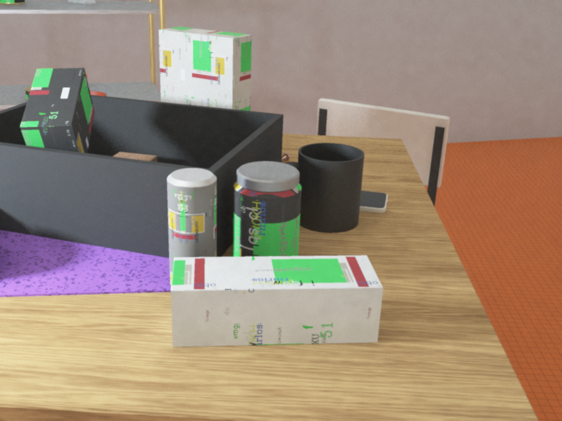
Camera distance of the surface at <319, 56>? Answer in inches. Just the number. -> 169.7
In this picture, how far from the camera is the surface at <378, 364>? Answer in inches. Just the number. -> 25.2
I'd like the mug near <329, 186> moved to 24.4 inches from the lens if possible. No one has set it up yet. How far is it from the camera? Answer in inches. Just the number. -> 35.4
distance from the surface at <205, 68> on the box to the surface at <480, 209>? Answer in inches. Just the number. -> 106.5
